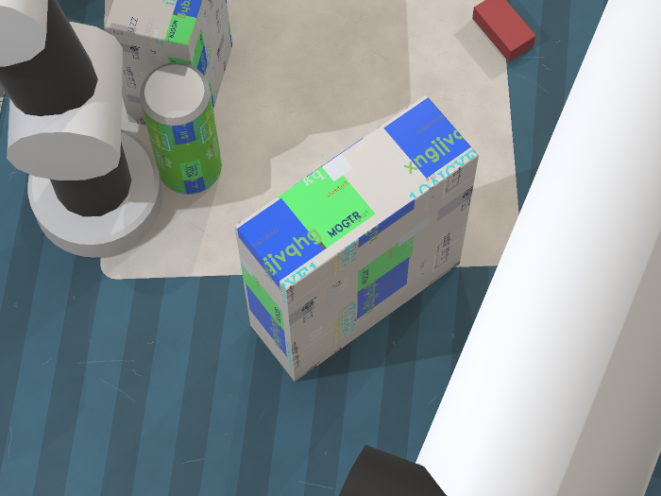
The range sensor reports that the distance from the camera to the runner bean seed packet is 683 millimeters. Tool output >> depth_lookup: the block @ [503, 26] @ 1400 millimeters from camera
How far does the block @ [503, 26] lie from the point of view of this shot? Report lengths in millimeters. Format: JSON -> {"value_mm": 1400}
